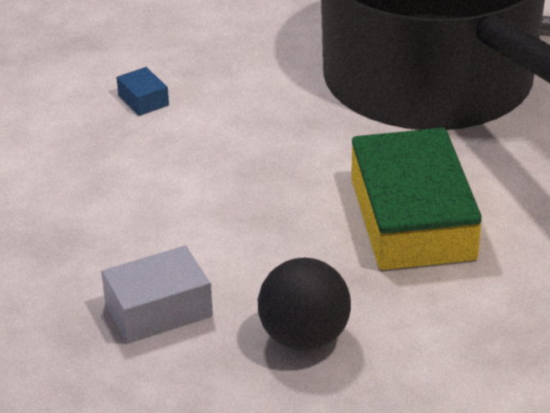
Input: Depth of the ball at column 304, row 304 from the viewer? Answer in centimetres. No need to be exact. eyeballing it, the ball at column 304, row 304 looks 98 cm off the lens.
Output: 84 cm
